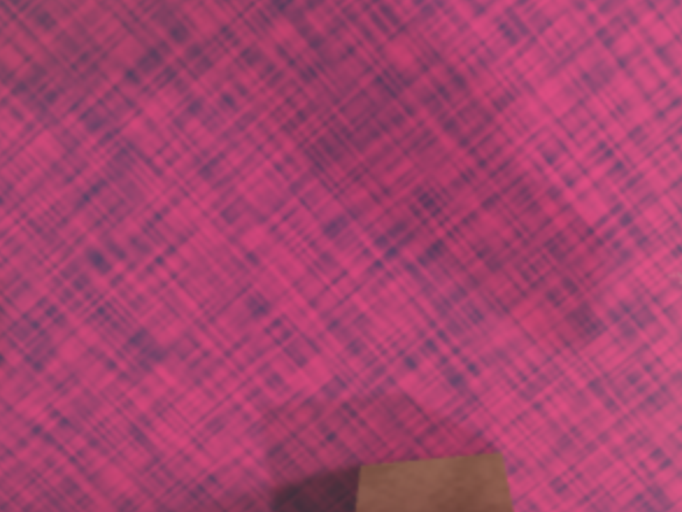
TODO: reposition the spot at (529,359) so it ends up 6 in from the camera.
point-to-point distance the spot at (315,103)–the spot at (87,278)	2 in
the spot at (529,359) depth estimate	7 in
